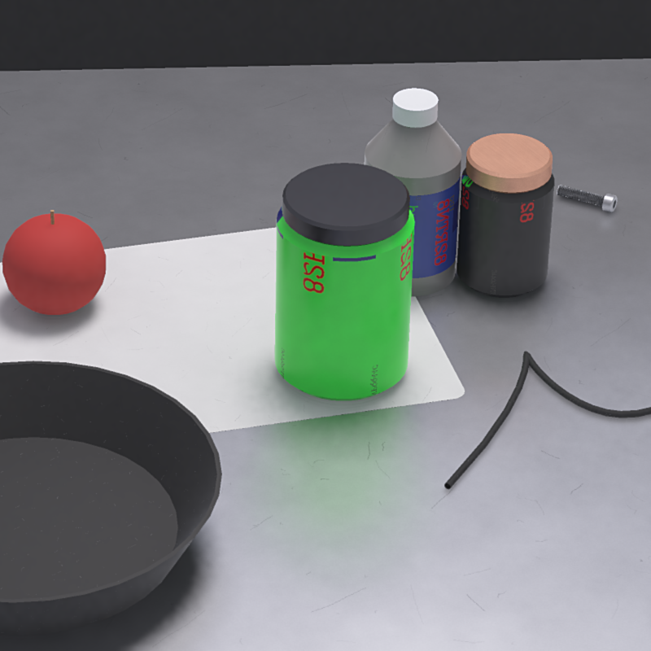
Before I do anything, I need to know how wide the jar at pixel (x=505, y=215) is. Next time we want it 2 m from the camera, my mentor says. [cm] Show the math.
Depth ≈ 189.9 cm
Edge pixels: (460, 212), (551, 218)
Size in the image = √((551 - 460)² + (218 - 212)²) = 91 px
Focal length ≈ 2800 px
Physical size = depth × size in the image / focal length = 189.9 × 91 / 2800 = 6.2 cm
